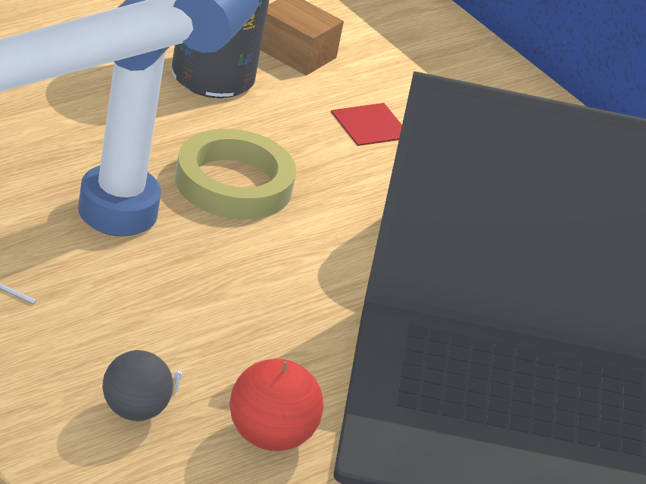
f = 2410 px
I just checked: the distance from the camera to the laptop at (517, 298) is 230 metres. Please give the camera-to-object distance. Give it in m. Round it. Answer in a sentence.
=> I think there's been a mix-up: it looks like 2.1 metres, not 230 metres.
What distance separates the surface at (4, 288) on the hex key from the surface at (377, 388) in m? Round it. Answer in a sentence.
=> The distance is about 0.3 metres.
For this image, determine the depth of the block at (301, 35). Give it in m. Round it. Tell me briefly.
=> Maybe 2.4 metres.
